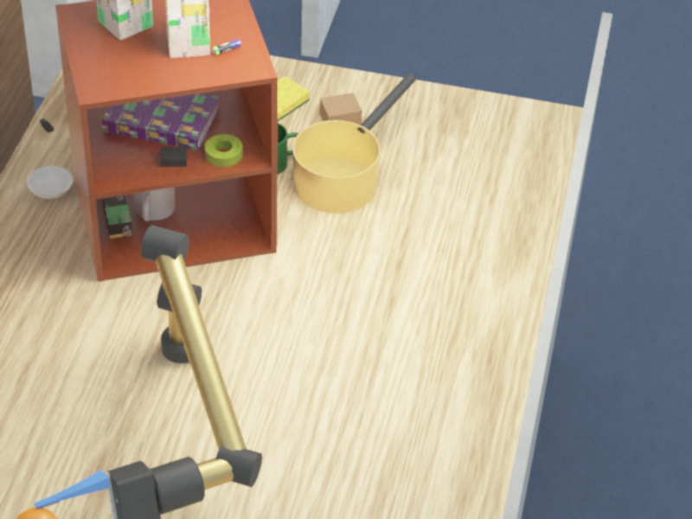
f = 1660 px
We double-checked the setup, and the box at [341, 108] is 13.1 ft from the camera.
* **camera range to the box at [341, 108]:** 13.1 ft
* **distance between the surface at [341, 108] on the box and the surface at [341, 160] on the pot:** 0.5 ft
